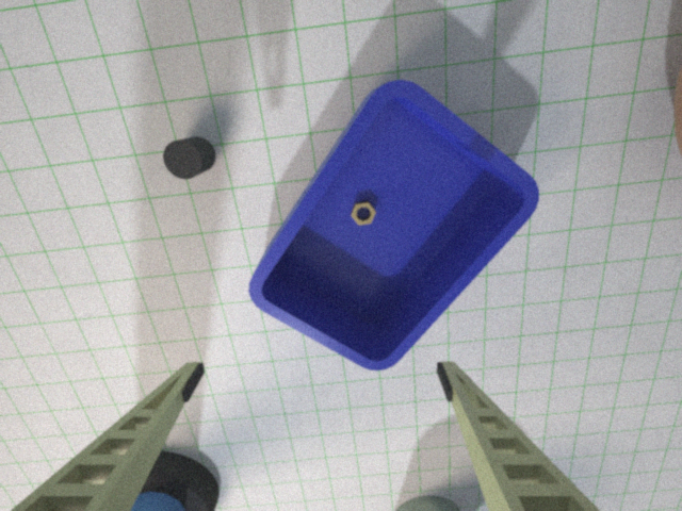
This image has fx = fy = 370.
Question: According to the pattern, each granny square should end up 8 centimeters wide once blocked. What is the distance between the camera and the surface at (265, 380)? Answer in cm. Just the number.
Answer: 28

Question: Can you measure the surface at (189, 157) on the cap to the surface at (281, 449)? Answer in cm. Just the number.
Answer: 24

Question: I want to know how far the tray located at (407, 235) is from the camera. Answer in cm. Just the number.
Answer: 23

